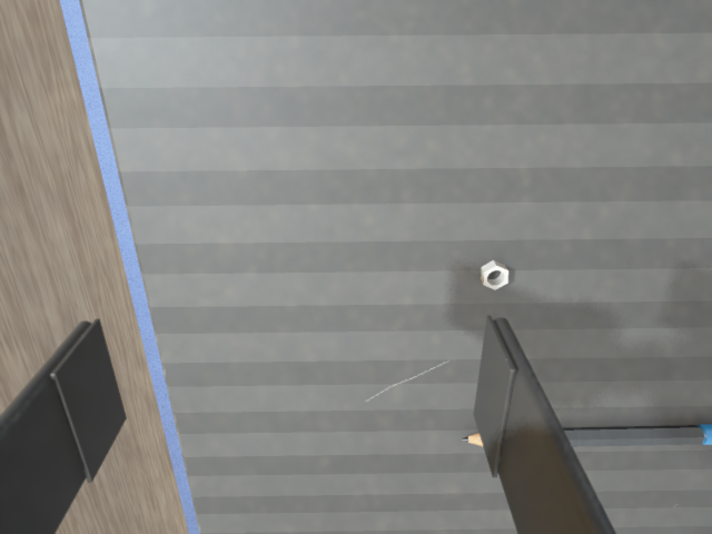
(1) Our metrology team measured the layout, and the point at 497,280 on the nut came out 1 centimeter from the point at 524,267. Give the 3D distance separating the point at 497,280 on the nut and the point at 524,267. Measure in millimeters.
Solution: 10
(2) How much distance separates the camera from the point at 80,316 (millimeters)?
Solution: 610
